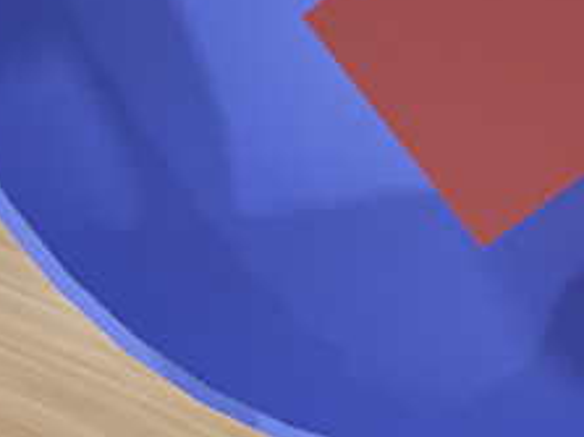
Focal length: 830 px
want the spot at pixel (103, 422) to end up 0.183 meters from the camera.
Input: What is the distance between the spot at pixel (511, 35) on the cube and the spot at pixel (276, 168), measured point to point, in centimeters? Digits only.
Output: 5.7
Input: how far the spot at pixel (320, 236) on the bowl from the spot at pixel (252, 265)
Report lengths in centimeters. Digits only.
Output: 1.2
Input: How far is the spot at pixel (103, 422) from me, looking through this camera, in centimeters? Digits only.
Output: 17.8
